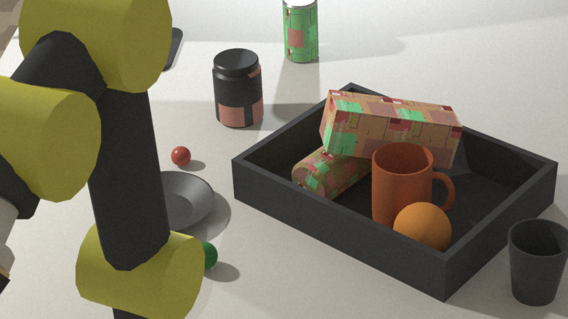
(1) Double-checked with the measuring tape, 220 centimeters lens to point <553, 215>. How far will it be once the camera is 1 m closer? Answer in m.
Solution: 1.2 m.
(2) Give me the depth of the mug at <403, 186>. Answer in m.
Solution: 2.096 m.
